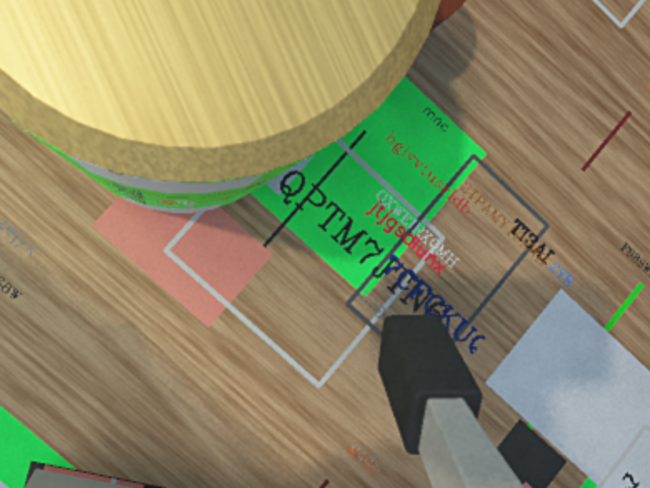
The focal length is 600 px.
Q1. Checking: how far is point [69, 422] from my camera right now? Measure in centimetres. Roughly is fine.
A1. Approx. 17 centimetres

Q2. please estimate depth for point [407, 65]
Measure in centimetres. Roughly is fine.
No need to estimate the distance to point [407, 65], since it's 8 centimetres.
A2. 8 centimetres

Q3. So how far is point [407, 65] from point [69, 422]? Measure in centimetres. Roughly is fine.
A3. Approx. 14 centimetres

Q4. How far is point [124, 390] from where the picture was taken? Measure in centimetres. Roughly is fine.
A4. Approx. 17 centimetres

